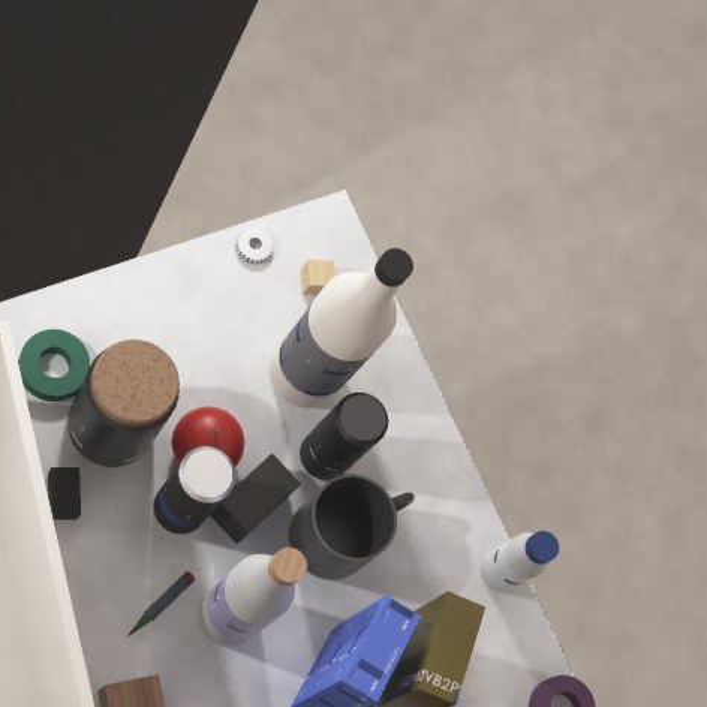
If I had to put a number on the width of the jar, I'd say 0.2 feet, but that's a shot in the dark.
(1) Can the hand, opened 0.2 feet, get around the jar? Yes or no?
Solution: No.
